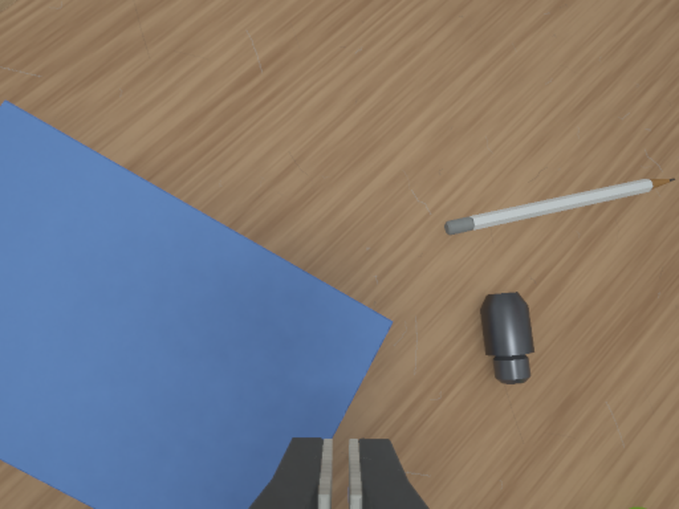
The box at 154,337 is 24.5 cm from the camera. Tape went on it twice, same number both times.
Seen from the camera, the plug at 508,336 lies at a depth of 27.3 cm.
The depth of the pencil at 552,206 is 30.7 cm.
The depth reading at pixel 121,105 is 28.5 cm.
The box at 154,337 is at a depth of 24.5 cm.
